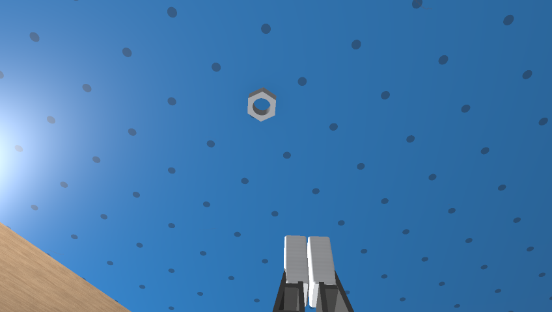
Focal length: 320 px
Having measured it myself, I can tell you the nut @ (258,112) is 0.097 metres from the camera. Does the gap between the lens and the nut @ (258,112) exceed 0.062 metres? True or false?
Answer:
True
